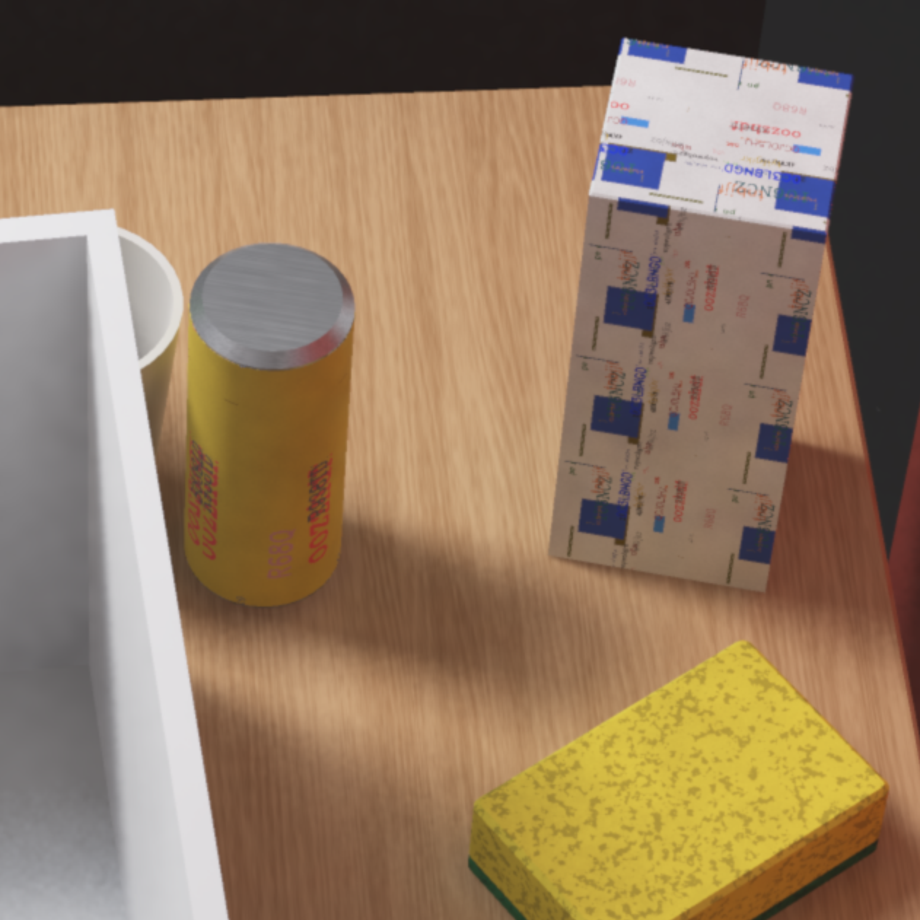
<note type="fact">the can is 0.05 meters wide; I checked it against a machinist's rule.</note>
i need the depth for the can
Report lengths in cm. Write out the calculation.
Actual size = 5.0 cm (given)
Opposite edges: (187, 423), (348, 426)
Size in pixels = sqrt((348 - 187)**2 + (426 - 423)**2) = 161 px
Focal length ~ 5030 px
Distance = focal length * actual size / size in pixels = 5030 * 5.0 / 161 = 156.2 cm
